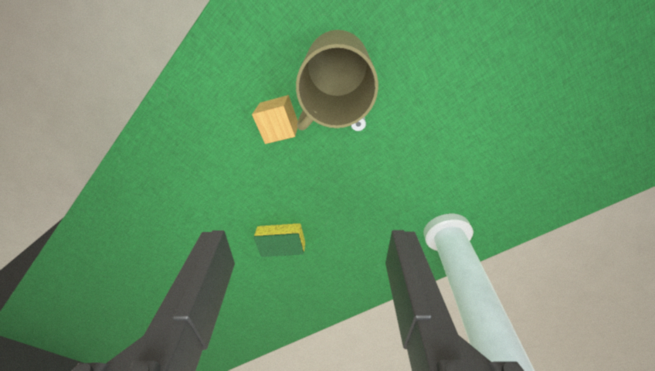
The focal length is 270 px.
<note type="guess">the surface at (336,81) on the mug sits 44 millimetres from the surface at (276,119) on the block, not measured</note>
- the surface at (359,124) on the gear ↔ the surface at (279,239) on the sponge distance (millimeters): 277
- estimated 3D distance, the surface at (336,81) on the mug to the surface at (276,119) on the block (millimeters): 101
